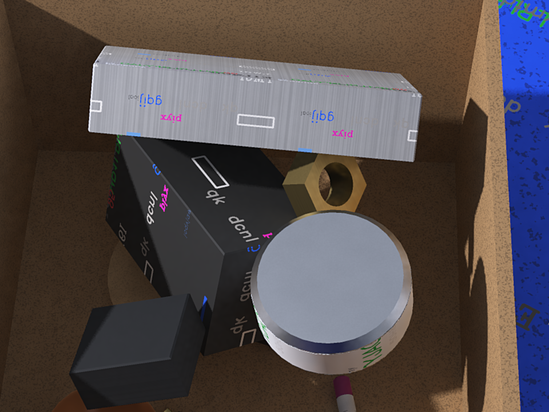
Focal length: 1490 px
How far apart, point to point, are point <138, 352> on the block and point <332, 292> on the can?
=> roughly 109mm
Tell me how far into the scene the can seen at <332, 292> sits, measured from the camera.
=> roughly 775mm
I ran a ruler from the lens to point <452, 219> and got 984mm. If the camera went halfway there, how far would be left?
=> 492mm
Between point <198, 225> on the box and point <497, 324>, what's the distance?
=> roughly 175mm
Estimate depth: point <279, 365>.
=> roughly 926mm
